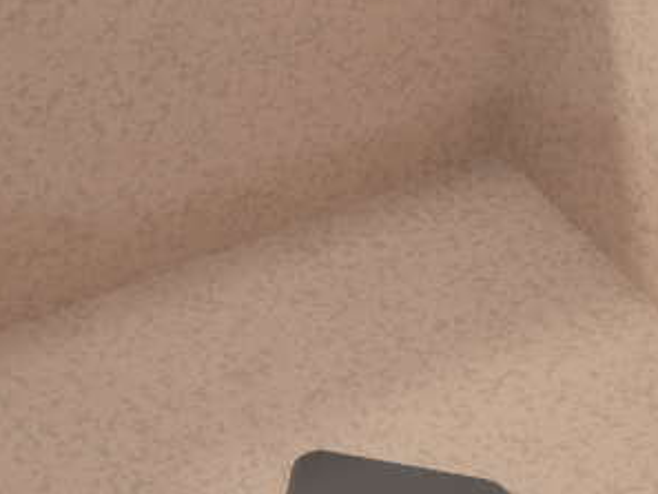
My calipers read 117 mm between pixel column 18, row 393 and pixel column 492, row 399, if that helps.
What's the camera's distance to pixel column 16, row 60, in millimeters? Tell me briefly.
It's 541 mm away.

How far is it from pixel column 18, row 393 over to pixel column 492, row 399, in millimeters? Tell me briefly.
You said it's 117 mm.

